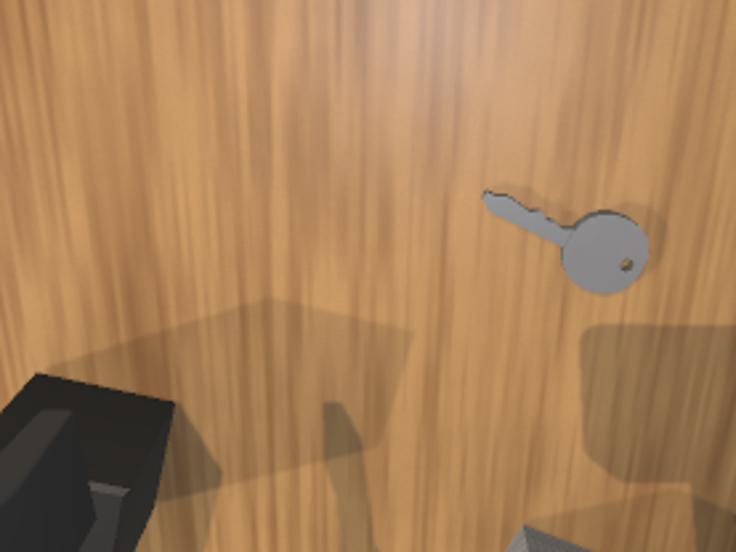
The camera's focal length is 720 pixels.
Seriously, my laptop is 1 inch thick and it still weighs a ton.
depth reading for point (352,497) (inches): 9.7
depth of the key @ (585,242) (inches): 7.9
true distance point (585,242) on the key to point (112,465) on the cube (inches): 5.6
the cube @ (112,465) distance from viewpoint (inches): 8
